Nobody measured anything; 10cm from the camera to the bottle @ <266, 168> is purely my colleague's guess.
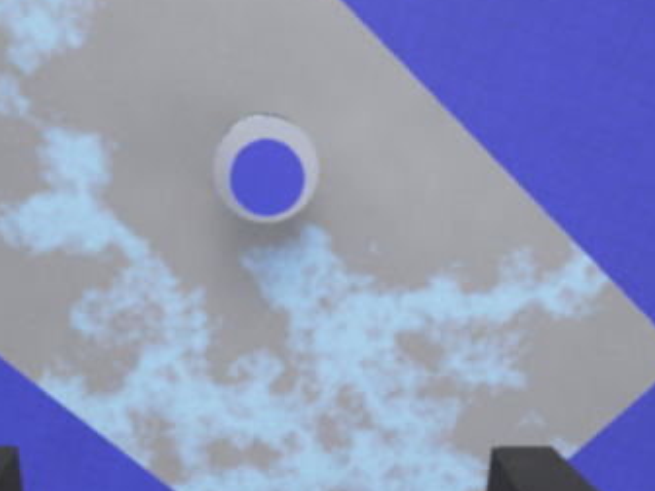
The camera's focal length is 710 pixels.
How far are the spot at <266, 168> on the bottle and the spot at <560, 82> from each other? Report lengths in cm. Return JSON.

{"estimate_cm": 19}

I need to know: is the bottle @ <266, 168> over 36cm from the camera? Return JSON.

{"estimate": false}

